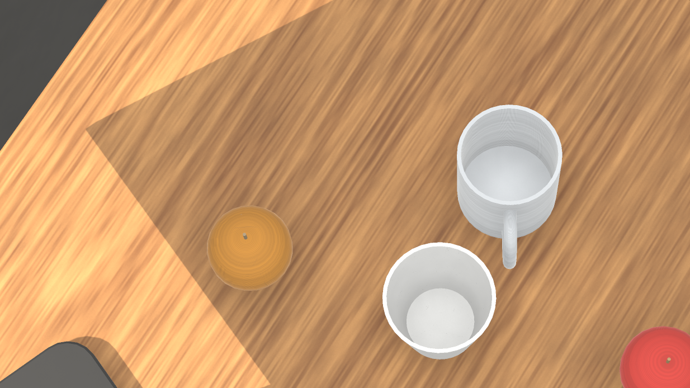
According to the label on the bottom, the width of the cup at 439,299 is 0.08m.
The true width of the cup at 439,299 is 0.08m.
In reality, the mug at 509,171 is 0.07m wide.
